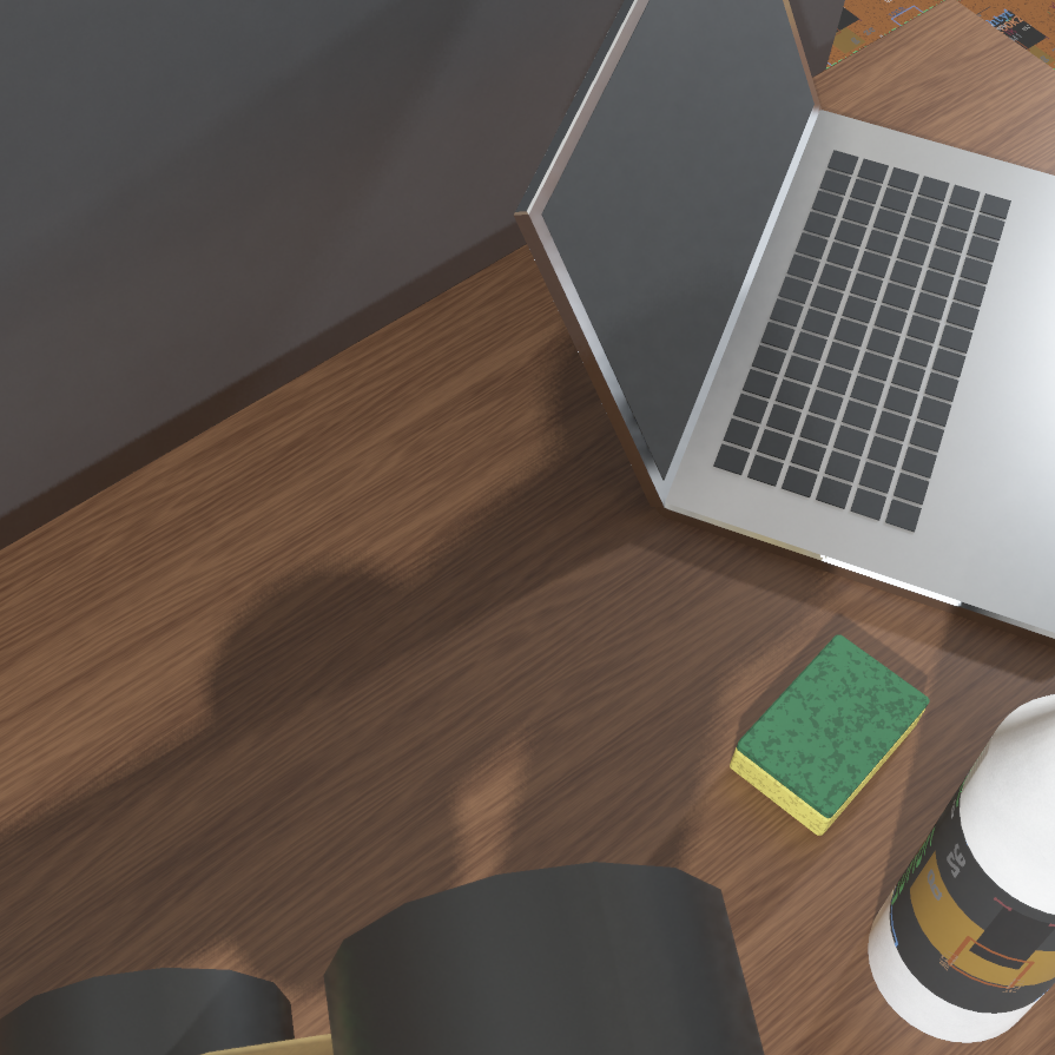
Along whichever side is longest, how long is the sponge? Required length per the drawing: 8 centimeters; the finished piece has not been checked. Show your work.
Depth ≈ 84.3 cm
Edges: (770, 799), (884, 666)
Span in the image = √((884 - 770)² + (799 - 666)²) = 175 px
Focal length ≈ 1740 px
Actual span = depth · span in the image / focal length = 84.3 · 175 / 1740 = 8.5 cm
